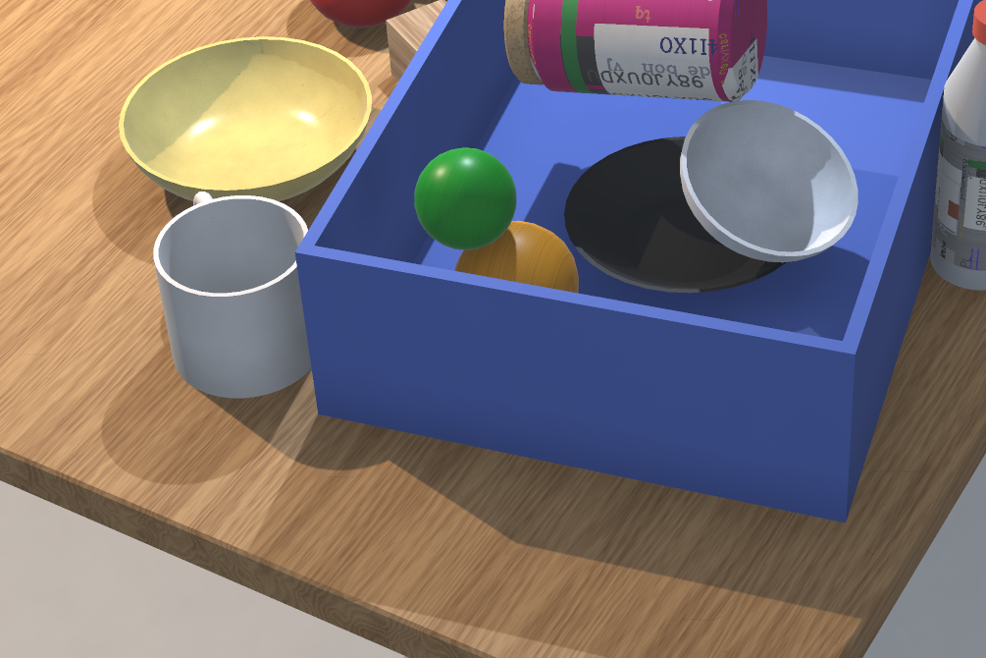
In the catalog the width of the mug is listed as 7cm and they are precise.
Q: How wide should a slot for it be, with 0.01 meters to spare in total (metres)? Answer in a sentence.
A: That would be 0.08 meters.
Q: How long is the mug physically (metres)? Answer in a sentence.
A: The true length of the mug, not its pixel size, is 0.1 meters.
